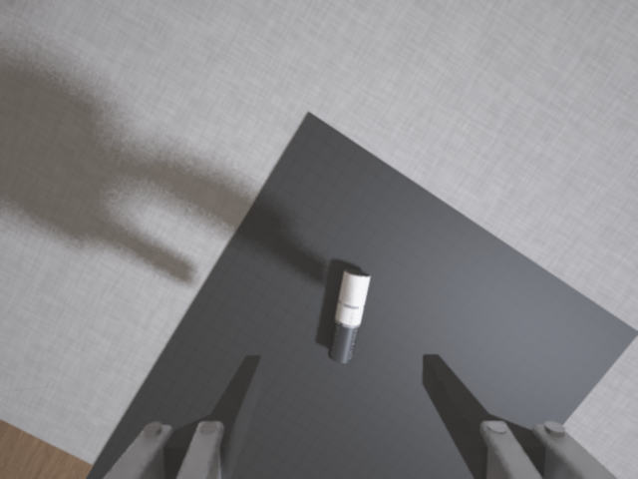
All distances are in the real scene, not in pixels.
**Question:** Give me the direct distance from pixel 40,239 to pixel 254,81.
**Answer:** 5.9 inches

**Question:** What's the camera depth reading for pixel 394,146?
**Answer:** 7.3 inches

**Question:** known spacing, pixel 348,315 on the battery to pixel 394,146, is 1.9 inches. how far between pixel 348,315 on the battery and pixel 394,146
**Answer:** 1.9 inches

